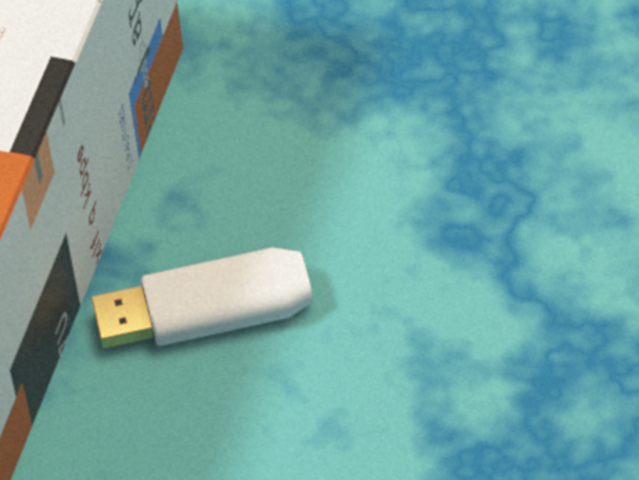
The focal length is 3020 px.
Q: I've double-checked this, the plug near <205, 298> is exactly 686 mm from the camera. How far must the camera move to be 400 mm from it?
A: Going by the figure you gave, it's 286 mm.
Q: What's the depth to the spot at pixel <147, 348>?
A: The camera is separated from the spot at pixel <147, 348> by 690 mm.
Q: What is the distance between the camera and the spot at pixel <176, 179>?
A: The distance between the lens and the spot at pixel <176, 179> is 719 mm.
